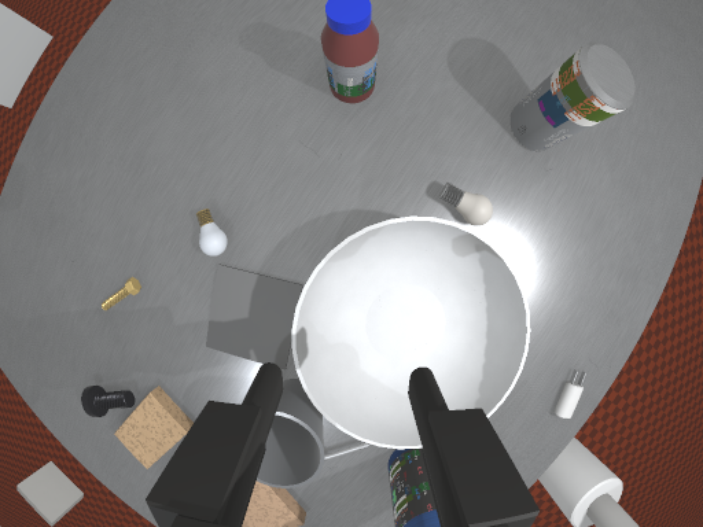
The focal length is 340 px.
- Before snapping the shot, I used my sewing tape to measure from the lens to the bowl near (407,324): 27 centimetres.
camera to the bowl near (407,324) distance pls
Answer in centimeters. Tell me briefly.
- Based on your figure, 27 centimetres.
